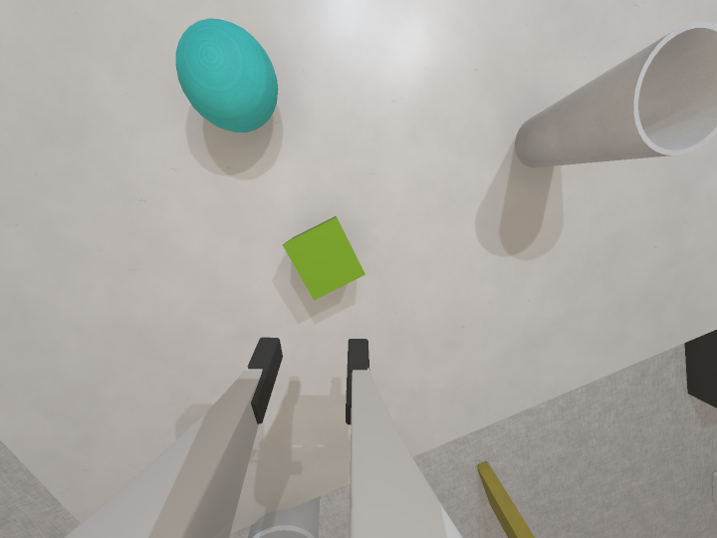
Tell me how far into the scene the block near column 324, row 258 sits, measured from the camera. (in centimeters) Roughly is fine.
20 centimeters.
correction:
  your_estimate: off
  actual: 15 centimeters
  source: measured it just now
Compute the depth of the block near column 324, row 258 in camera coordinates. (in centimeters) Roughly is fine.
15 centimeters.
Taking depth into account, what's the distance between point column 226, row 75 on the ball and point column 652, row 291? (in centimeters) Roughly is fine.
37 centimeters.
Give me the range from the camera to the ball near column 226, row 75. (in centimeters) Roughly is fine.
12 centimeters.
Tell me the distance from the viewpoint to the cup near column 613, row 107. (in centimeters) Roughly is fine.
12 centimeters.
